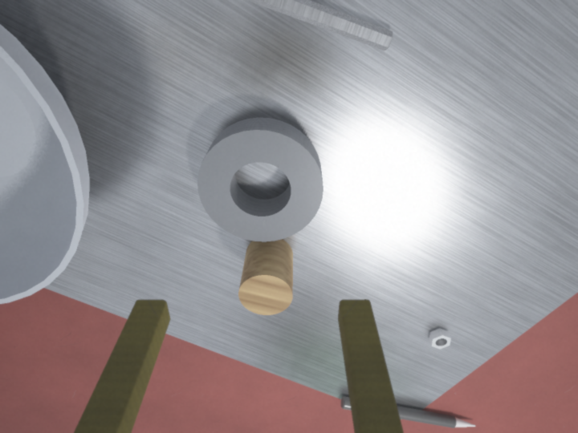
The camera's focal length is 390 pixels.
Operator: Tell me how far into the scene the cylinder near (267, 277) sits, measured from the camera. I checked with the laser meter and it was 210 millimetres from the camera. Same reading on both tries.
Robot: 210 millimetres
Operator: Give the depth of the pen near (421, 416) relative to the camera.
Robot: 327 millimetres
